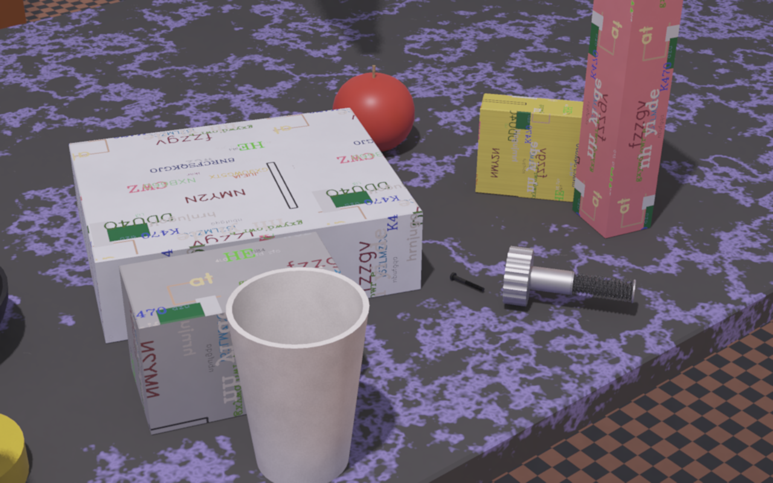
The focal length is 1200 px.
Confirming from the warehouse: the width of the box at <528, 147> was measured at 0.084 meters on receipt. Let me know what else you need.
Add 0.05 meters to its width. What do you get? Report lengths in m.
0.134
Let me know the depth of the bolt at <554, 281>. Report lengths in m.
0.884
